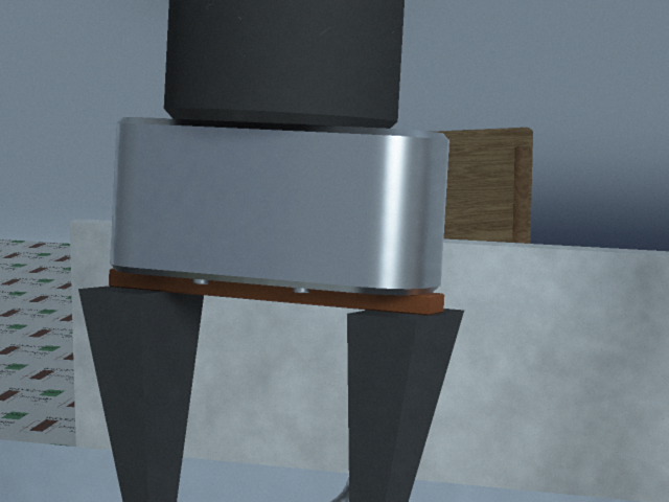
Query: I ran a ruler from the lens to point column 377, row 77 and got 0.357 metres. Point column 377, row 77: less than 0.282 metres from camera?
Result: no
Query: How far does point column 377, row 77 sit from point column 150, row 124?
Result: 0.054 metres
